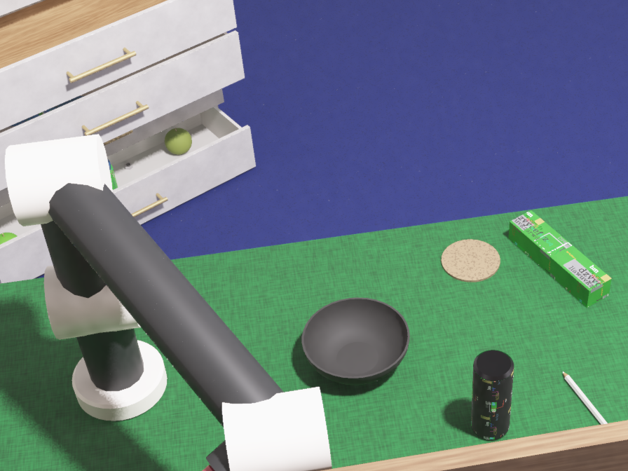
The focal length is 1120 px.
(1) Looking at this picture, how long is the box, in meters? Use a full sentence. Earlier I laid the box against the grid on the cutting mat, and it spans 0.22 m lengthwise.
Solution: The span of the box along its longest direction is 0.22 m.
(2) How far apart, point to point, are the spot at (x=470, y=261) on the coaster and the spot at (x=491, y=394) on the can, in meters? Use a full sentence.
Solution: The spot at (x=470, y=261) on the coaster and the spot at (x=491, y=394) on the can are 0.41 m apart.
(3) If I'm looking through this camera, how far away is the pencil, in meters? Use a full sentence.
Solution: The distance between the lens and the pencil is 1.76 m.
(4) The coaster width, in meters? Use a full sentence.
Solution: Edge to edge, the coaster spans 0.1 m.
